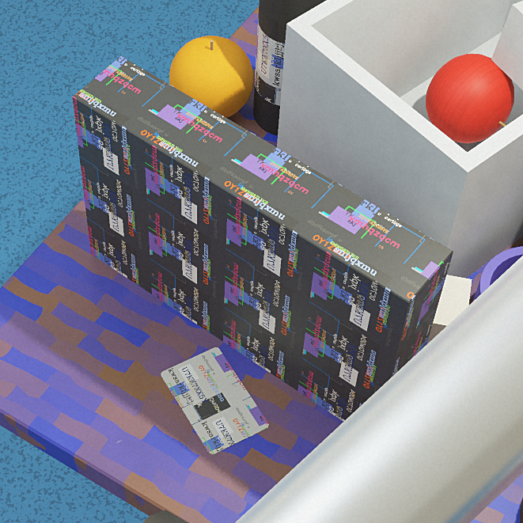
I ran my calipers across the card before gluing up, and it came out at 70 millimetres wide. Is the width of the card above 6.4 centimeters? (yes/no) yes
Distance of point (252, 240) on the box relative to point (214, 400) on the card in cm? Straight line: 21.3 centimeters.
